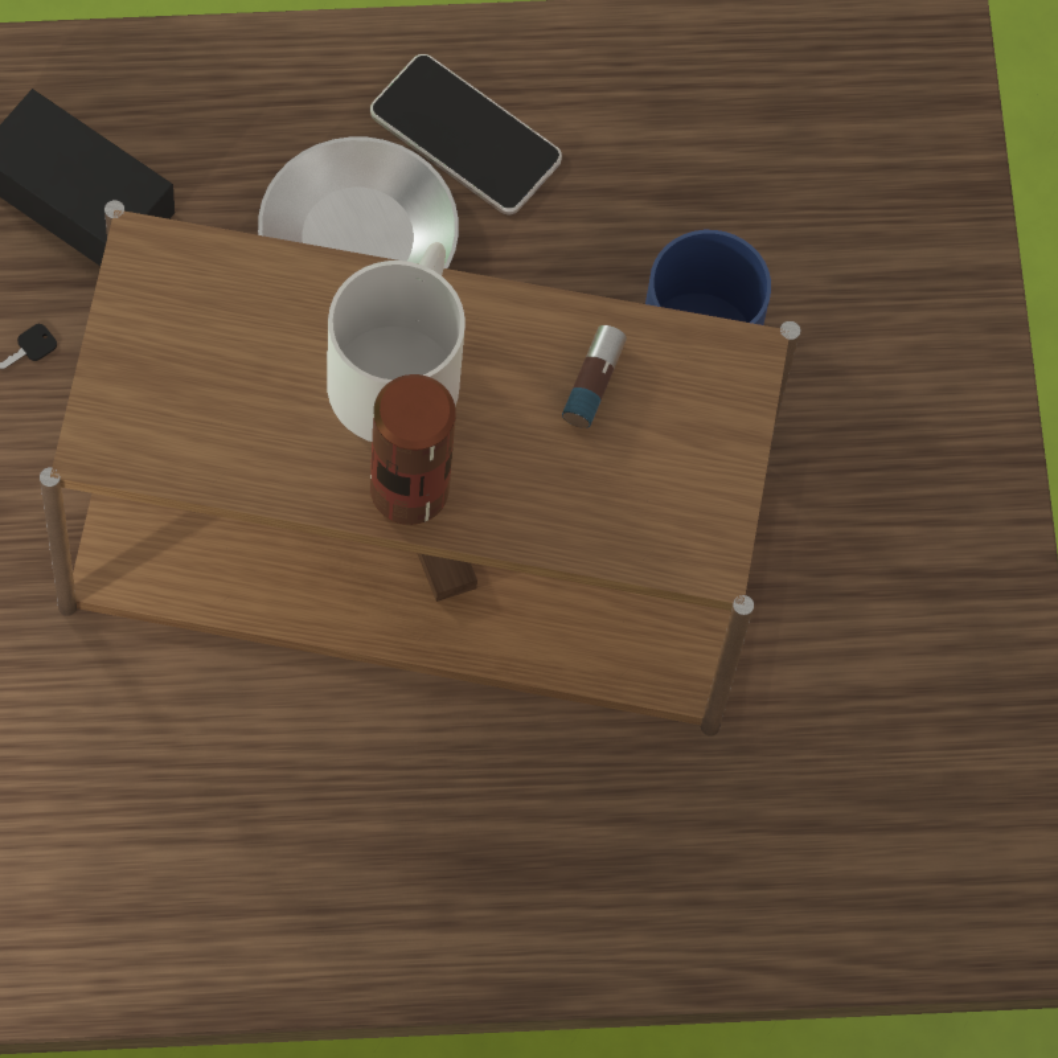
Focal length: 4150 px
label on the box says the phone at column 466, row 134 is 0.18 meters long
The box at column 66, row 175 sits 3.96 meters from the camera.
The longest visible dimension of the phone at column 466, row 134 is 0.18 meters.
